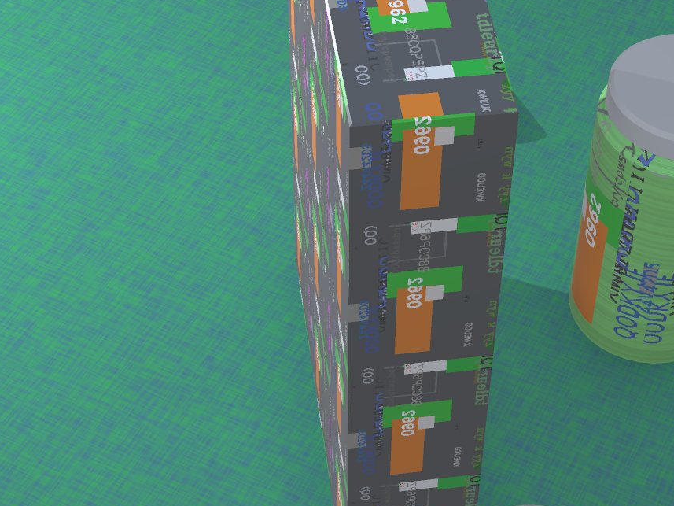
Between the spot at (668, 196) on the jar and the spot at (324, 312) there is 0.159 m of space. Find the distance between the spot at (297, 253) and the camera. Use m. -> roughly 0.847 m
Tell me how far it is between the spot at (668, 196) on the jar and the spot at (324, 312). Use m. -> 0.159 m
